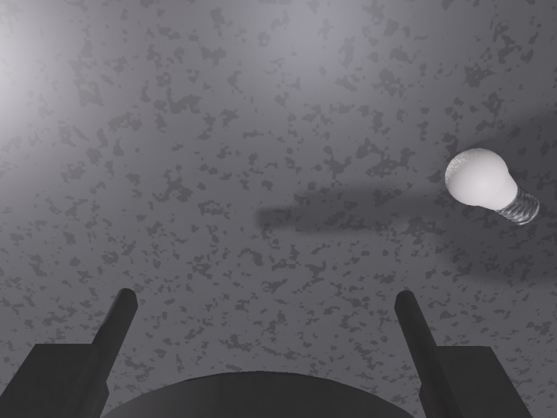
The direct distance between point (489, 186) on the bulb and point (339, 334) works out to 11.2 centimeters.
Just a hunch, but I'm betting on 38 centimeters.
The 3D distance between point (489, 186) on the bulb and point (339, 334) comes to 11.2 centimeters.
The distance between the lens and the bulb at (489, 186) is 15 centimeters.
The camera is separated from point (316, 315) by 21.1 centimeters.
